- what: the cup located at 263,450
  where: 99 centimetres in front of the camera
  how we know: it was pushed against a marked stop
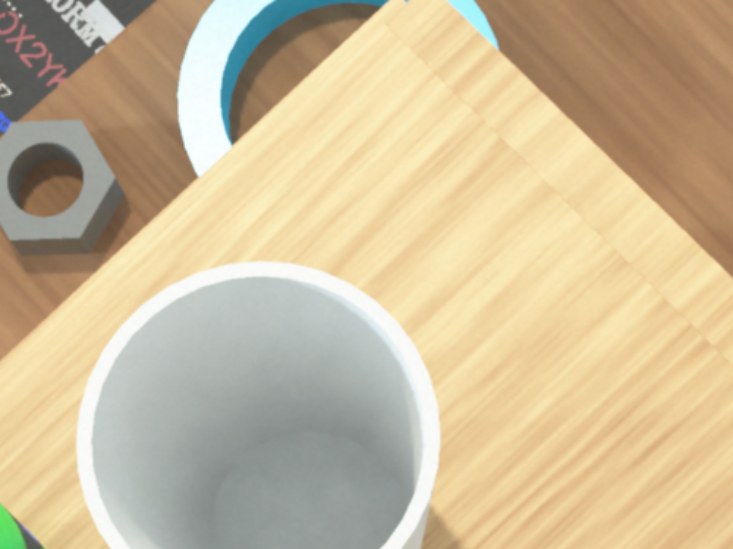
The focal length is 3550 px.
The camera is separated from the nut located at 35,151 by 133 centimetres.
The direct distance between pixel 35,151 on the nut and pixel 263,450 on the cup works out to 37 centimetres.
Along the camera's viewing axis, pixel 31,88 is 254 centimetres out.
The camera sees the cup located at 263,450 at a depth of 99 centimetres.
